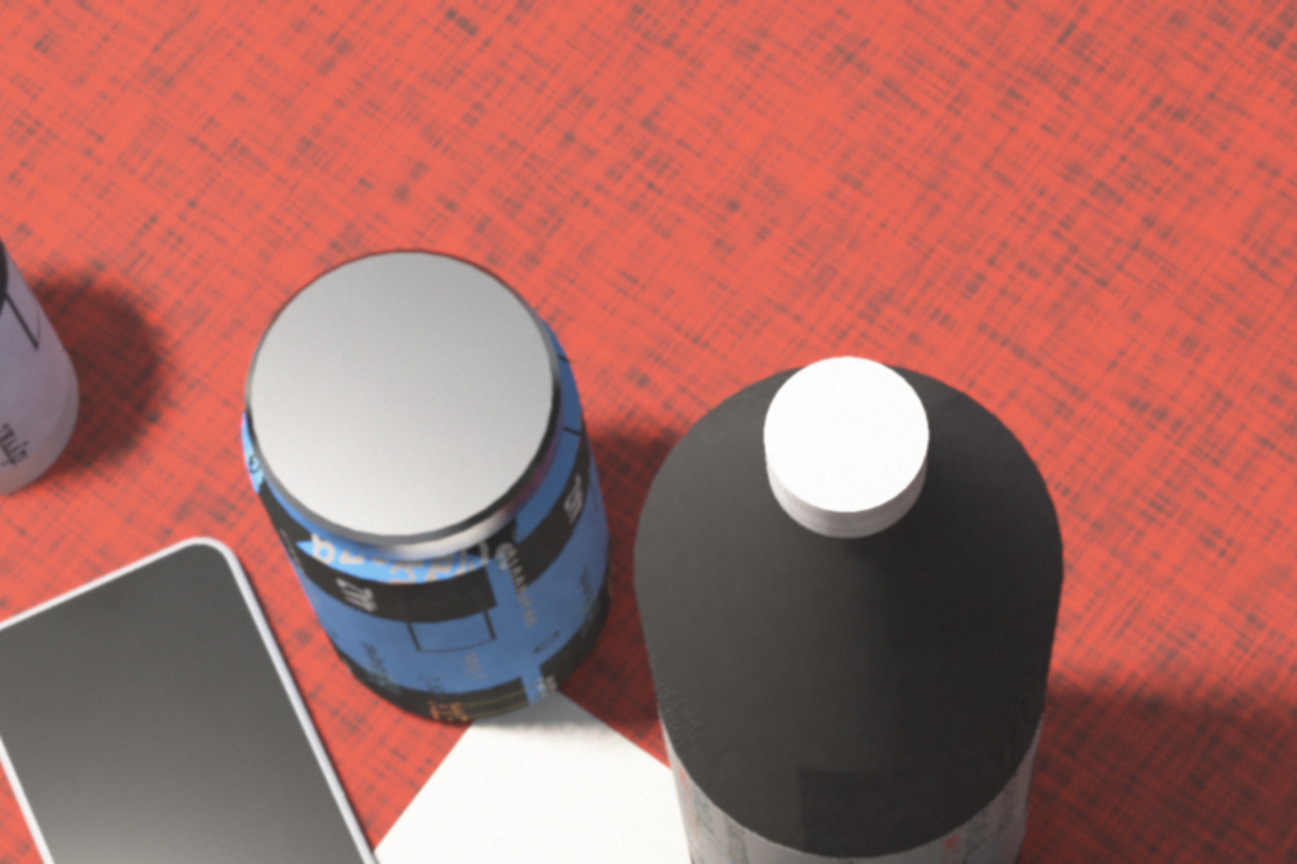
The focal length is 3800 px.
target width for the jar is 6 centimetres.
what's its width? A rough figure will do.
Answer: 8 centimetres
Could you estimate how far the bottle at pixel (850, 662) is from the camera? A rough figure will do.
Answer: 74 centimetres
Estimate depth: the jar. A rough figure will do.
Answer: 87 centimetres
